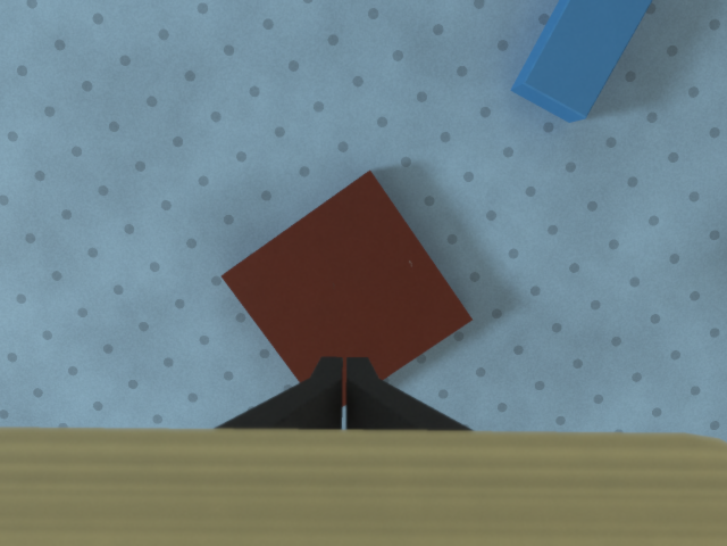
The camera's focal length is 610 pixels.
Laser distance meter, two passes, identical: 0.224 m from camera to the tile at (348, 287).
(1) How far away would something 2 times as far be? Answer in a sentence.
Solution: Going by the figure you gave, it's 0.448 m.
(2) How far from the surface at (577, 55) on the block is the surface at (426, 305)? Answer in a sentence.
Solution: It comes to 0.1 m.
